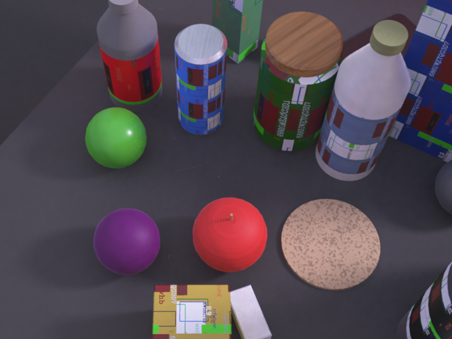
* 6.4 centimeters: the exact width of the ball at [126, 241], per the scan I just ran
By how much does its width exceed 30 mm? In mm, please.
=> 34 mm
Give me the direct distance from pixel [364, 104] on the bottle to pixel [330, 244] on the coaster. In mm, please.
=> approximately 159 mm
